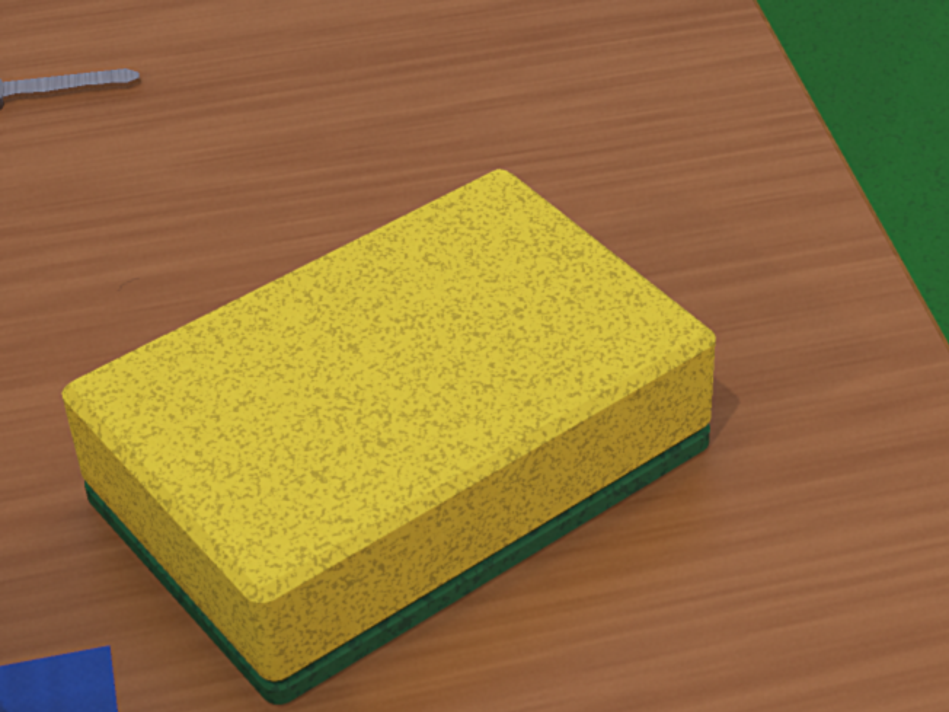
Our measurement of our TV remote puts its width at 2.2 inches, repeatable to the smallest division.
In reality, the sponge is 2.9 inches wide.
